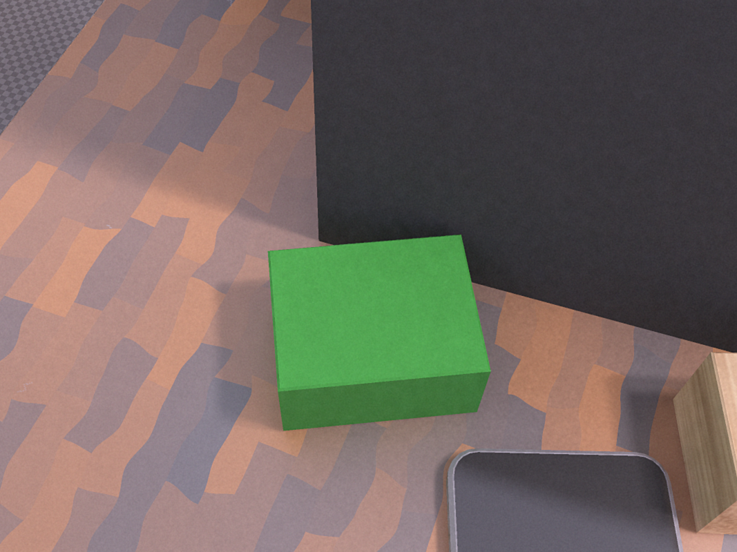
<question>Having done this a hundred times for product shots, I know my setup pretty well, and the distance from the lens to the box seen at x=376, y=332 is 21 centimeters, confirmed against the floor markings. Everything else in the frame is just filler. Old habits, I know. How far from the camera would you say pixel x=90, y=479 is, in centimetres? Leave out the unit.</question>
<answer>21.4</answer>
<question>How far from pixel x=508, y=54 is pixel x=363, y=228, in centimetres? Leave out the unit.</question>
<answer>7.9</answer>
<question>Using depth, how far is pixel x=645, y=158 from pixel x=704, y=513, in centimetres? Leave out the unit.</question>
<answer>8.6</answer>
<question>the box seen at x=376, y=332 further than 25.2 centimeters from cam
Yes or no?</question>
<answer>No</answer>
